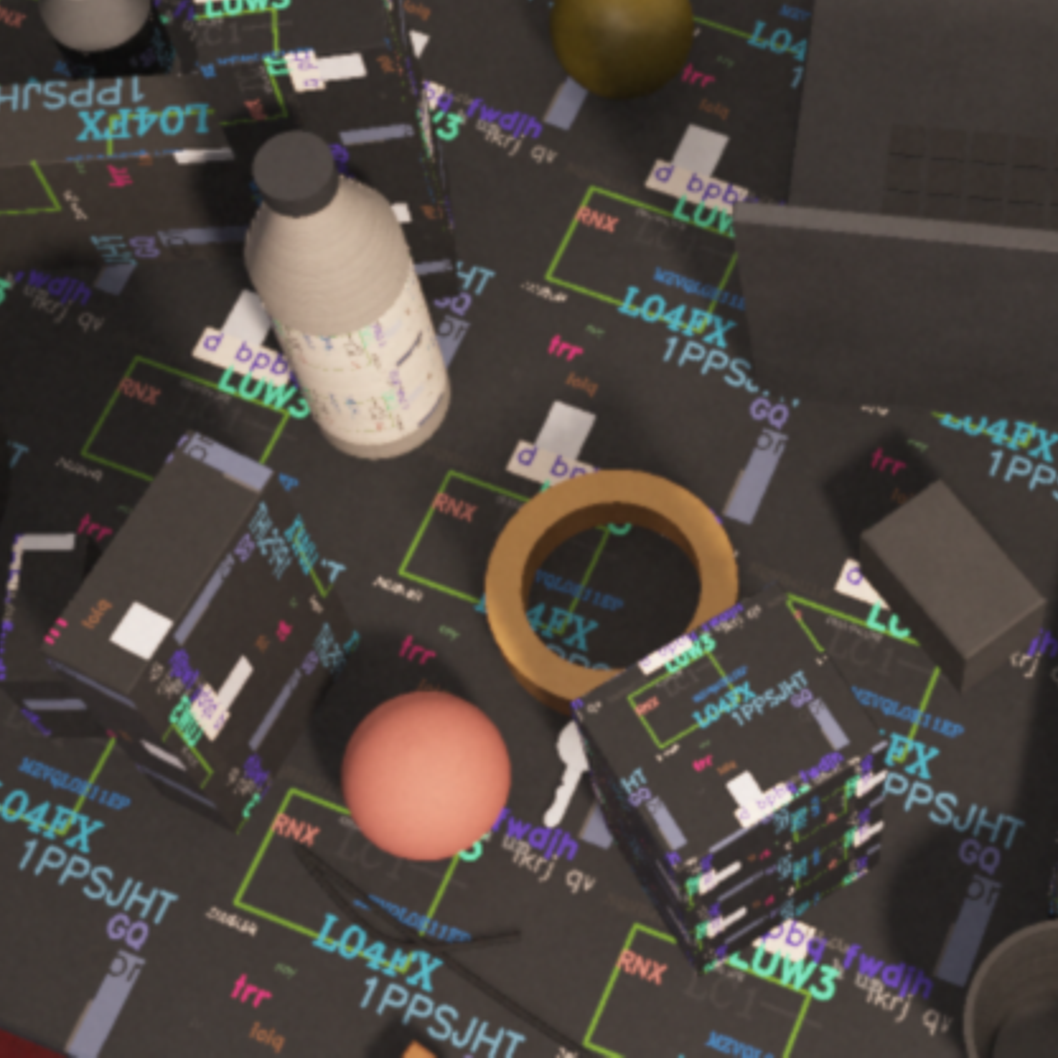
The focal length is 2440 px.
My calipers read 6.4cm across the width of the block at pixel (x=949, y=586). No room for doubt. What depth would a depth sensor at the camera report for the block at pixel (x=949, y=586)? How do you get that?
Actual size: about 6.4 cm (as stated)
Opposite edges: (904, 623), (997, 544)
Apparent size = sqrt((997 - 904)^2 + (623 - 544)^2) = 122 px
Distance = focal length * actual size / apparent size = 2440 * 6.4 / 122 = 128.0 cm
